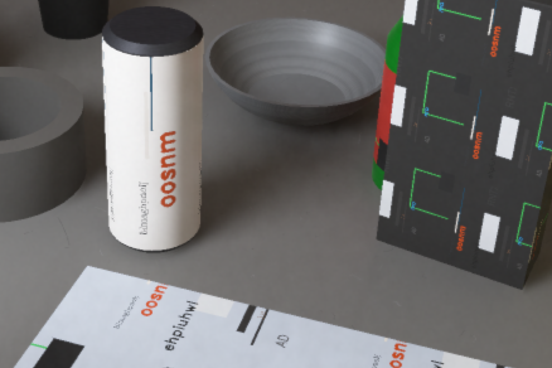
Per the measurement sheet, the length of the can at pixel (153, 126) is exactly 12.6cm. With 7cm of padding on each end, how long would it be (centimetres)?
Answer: 26.6cm
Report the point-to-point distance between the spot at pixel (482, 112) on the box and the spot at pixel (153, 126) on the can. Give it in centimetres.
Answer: 15.6cm
